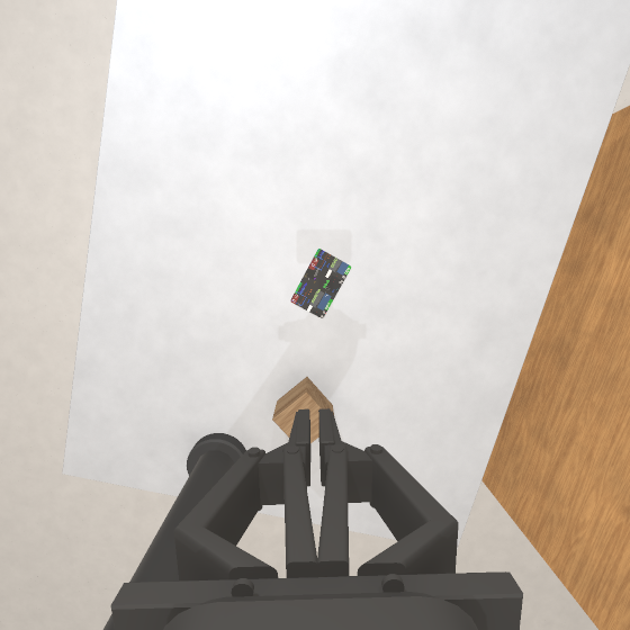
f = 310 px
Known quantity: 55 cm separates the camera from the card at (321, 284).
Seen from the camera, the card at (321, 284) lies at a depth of 55 cm.
